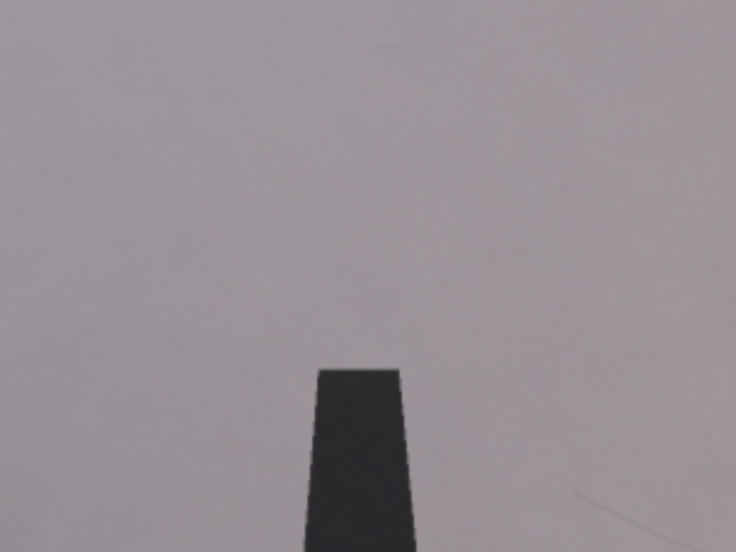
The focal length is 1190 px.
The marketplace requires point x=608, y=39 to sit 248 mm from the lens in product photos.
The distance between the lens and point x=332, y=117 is 251 mm.
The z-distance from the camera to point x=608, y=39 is 264 mm.
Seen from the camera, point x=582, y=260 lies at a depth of 266 mm.
